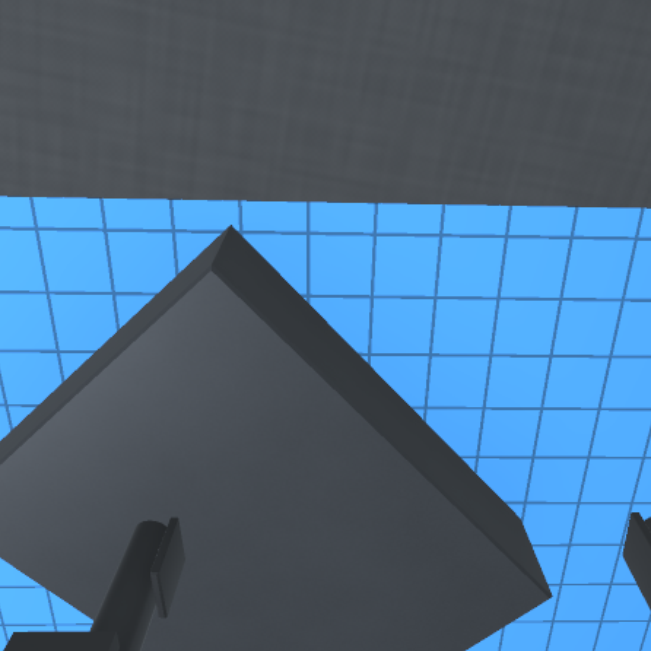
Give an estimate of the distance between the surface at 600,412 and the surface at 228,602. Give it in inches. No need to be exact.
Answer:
5 in
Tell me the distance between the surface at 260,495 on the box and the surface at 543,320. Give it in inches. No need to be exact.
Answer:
4 in
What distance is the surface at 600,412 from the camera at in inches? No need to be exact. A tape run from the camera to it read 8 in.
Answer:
8 in
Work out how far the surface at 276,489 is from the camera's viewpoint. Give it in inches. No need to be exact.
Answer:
7 in
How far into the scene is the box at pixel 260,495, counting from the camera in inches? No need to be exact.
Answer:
7 in
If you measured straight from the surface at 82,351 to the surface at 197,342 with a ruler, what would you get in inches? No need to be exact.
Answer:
2 in
